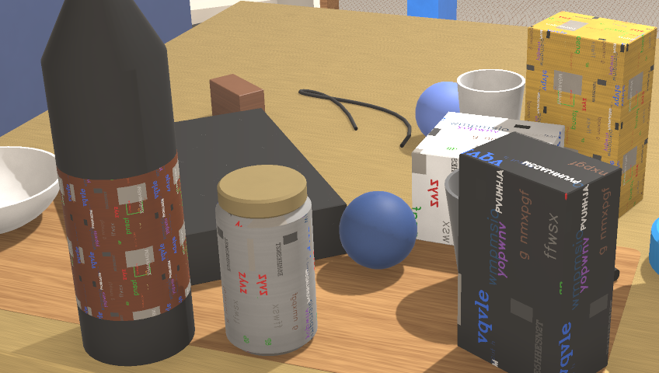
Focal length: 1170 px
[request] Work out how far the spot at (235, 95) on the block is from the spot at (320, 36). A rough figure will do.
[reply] 35 centimetres.
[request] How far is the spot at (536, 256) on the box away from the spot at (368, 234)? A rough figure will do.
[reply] 20 centimetres.
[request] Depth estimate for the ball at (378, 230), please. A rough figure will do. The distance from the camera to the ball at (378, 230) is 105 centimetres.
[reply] 105 centimetres.
